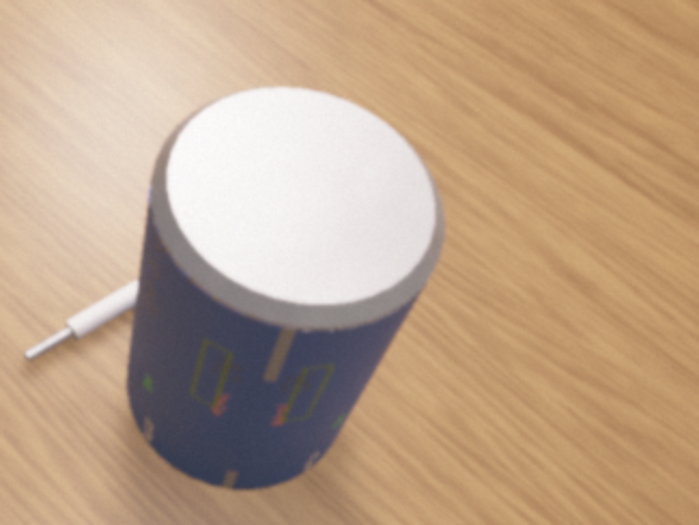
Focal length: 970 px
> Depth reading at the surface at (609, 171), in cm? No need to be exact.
Looks like 43 cm.
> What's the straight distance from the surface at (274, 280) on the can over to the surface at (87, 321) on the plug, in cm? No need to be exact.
It's about 12 cm.
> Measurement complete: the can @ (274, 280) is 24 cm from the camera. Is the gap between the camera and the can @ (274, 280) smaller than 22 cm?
No.
